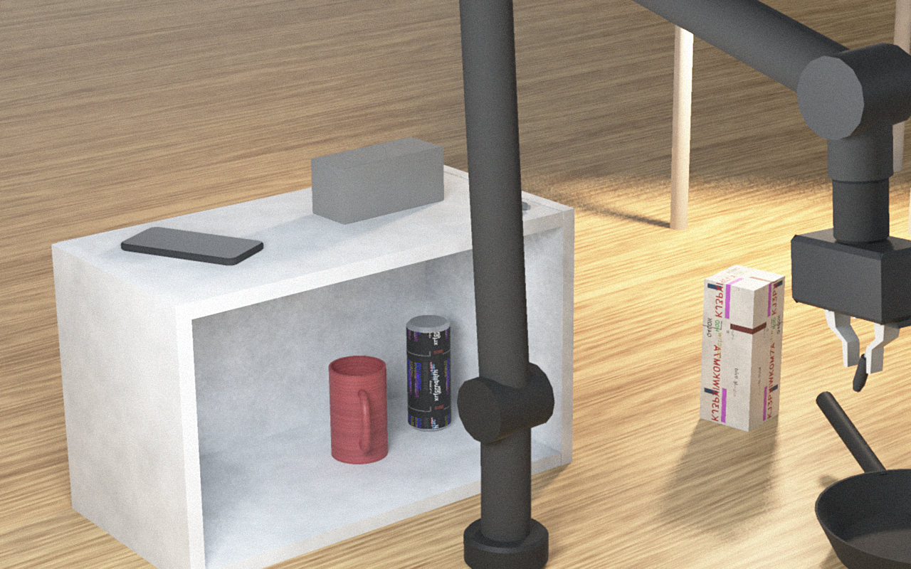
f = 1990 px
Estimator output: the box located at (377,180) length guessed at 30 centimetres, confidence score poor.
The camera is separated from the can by 237 centimetres.
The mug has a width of 7 centimetres.
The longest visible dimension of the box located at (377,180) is 16 centimetres.
